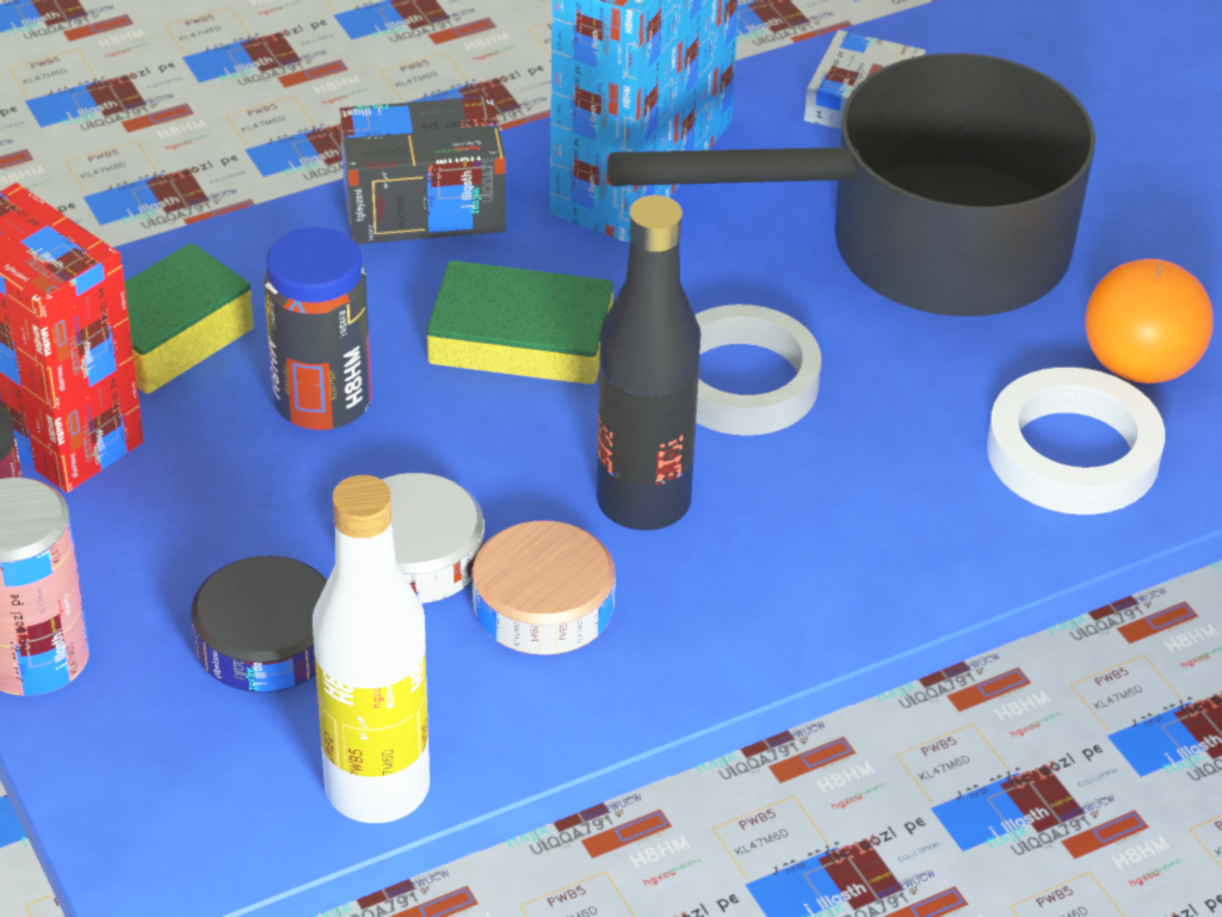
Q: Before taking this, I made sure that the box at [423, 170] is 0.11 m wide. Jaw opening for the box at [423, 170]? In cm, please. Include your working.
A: True size = 11.0 cm (as stated)
No estimate is needed, so the answer is 11.0 cm.
